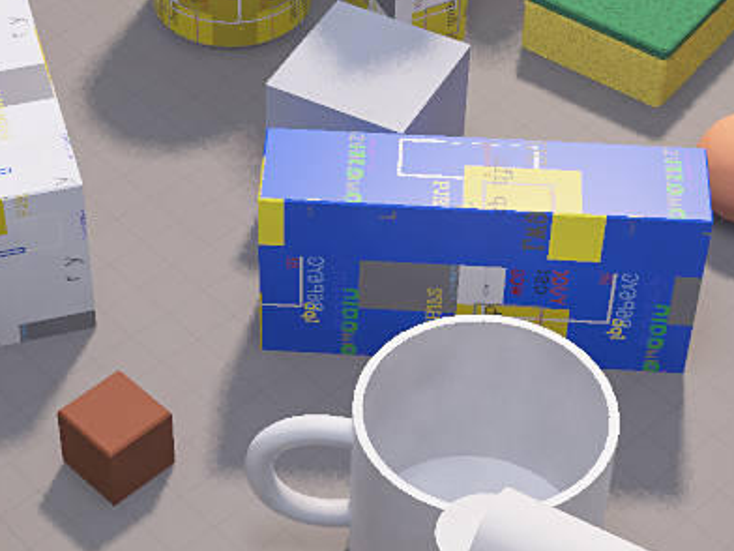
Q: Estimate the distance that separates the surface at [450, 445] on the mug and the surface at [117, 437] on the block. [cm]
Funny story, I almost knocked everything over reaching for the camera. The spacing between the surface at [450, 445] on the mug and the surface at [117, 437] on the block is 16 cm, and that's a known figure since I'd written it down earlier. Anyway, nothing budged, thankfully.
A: 16 cm
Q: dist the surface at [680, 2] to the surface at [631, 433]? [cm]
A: 28.8 cm
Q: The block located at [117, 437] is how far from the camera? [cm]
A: 98.5 cm
